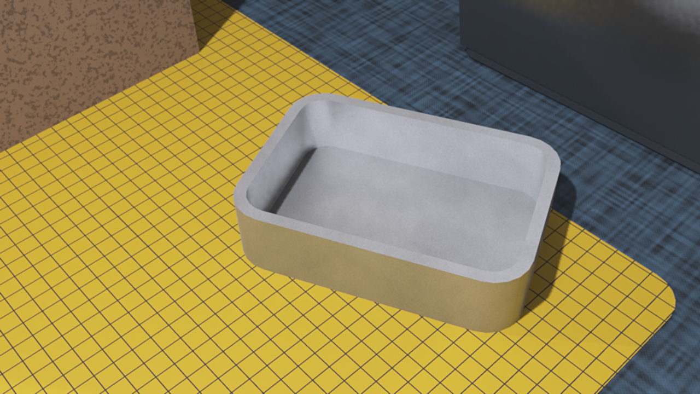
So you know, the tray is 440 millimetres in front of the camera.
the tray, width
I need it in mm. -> 156 millimetres
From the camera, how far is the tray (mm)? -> 440 millimetres
